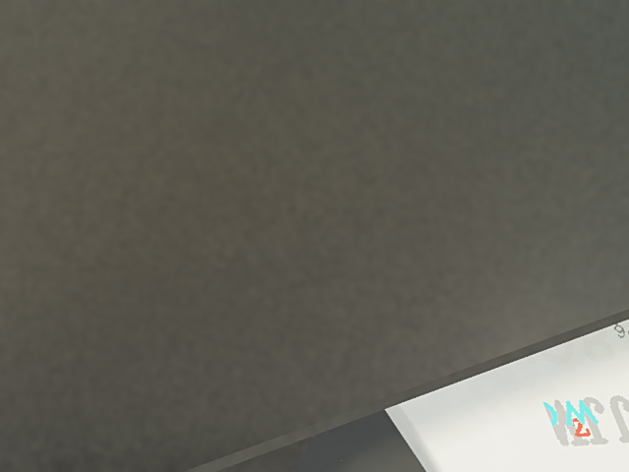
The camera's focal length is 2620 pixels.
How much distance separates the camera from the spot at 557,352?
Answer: 111.4 cm.
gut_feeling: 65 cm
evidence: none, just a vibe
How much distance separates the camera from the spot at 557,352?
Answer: 111.4 cm.
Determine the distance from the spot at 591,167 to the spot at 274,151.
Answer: 17.4 cm.
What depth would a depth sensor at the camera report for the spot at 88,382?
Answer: 76.5 cm.
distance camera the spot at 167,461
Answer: 85.4 cm.
